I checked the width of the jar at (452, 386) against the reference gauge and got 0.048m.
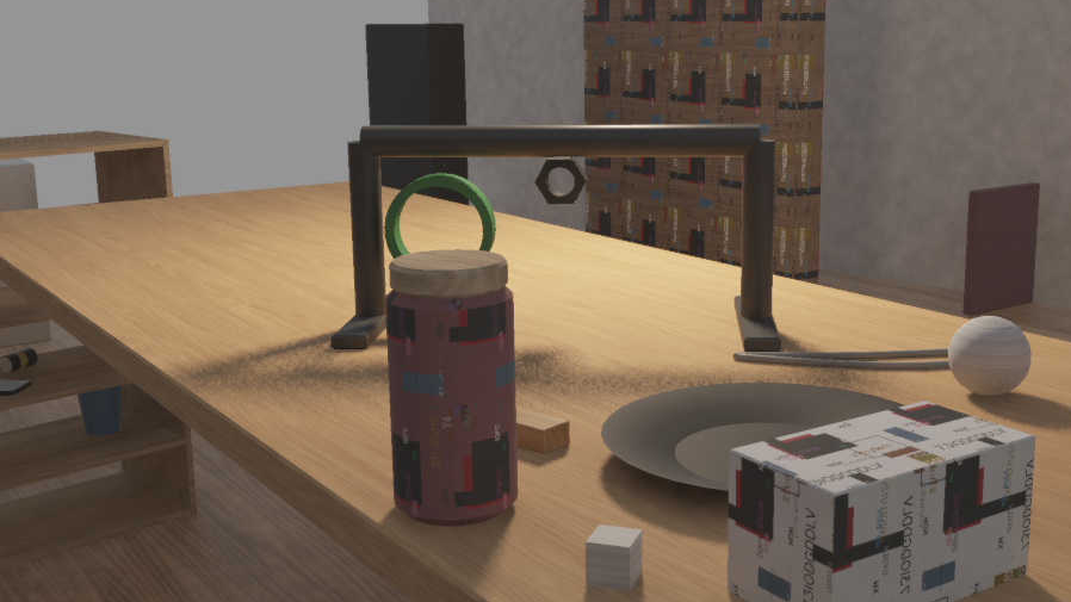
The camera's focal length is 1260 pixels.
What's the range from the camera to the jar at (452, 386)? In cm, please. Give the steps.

Physical size ~ 4.8 cm (from the question)
Edges: (388, 389), (514, 386)
Size in the image = sqrt((514 - 388)**2 + (389 - 386)**2) = 126 px
Distance from the camera = focal length * physical size / size in the image = 1260 * 4.8 / 126 = 48.0 cm
